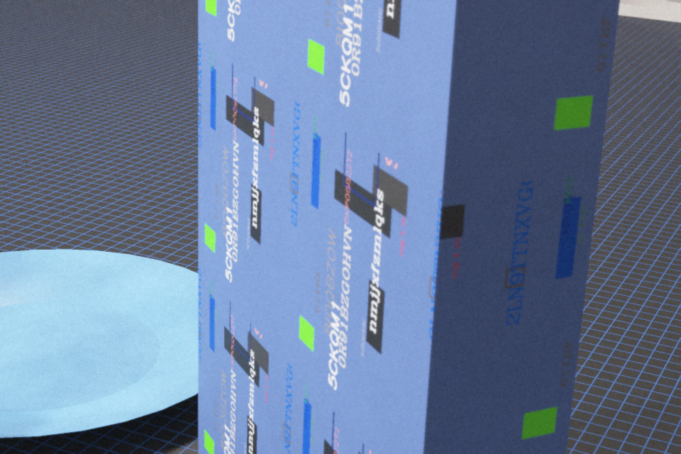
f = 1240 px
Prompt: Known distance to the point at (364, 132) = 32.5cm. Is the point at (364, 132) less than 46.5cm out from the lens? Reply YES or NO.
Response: YES

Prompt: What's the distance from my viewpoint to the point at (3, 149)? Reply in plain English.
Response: It's 89.8cm away.

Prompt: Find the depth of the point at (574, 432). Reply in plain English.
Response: The depth is 54.4cm.

